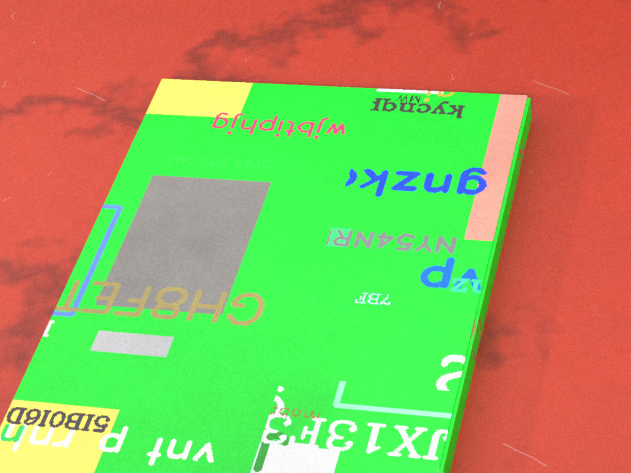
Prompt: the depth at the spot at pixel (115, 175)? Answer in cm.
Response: 62.6

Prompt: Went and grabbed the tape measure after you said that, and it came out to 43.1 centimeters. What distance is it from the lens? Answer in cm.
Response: 43.1

